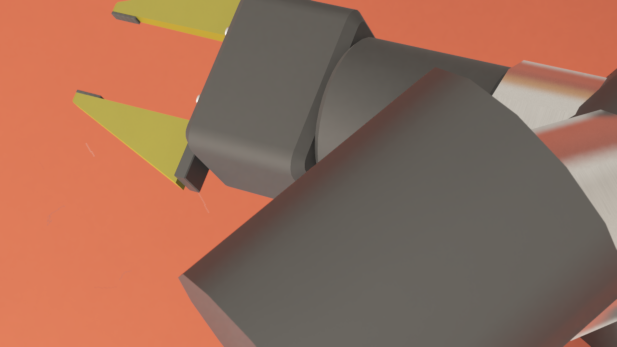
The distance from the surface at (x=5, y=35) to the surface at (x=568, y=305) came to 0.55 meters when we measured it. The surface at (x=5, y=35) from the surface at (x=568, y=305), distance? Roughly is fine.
0.55 meters

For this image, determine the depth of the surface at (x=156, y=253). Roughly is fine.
roughly 0.94 meters

